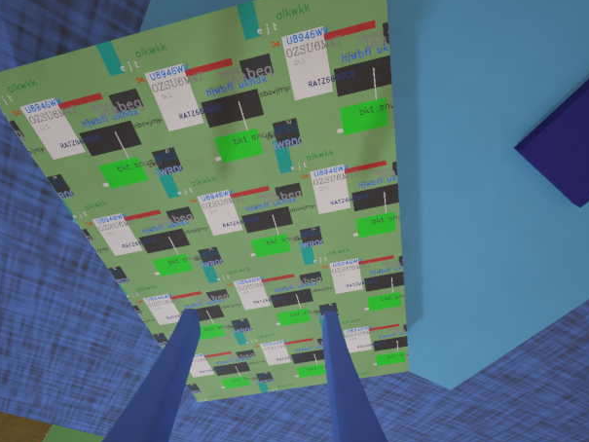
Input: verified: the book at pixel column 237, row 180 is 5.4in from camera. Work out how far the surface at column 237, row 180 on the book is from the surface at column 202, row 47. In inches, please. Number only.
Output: 2
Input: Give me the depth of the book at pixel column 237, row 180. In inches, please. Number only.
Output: 5.4
